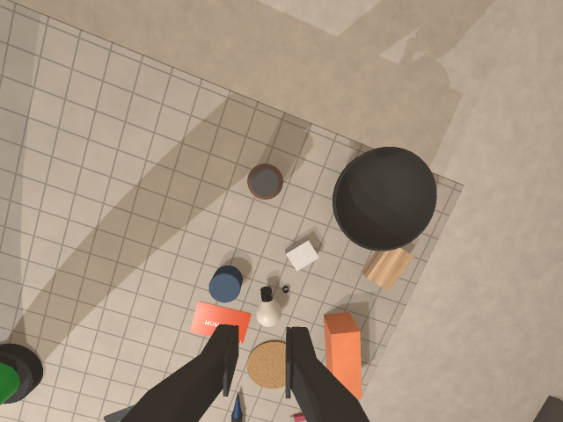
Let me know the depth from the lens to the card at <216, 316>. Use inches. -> 14.9 in
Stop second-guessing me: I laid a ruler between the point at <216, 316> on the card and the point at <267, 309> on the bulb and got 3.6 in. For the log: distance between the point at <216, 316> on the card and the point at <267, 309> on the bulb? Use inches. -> 3.6 in
